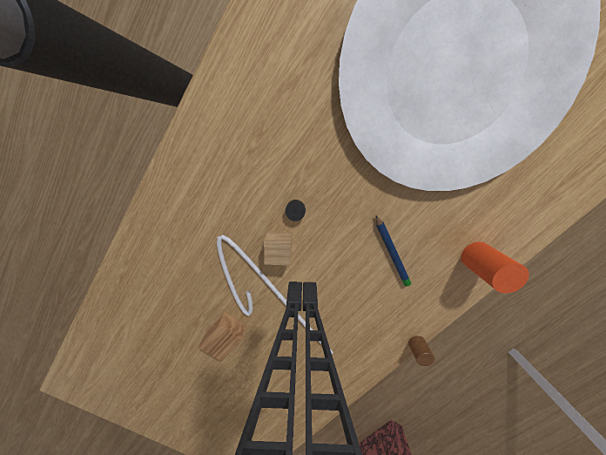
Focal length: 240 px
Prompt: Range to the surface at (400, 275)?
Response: 350 mm

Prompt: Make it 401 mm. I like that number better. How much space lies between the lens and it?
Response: 350 mm

